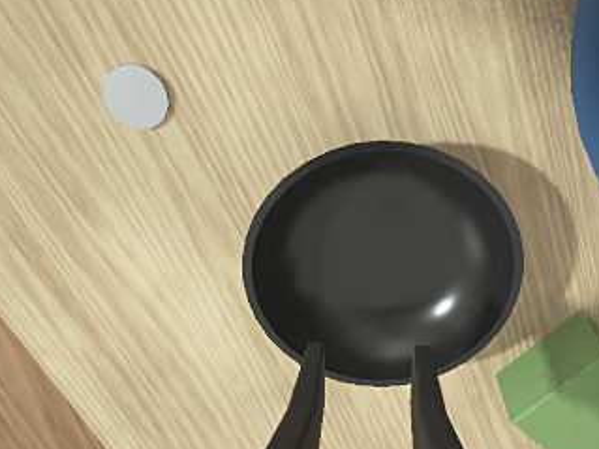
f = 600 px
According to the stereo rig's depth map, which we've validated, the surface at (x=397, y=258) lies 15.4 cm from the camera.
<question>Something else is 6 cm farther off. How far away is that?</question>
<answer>21.4 cm</answer>
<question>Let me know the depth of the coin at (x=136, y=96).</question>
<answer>14.5 cm</answer>
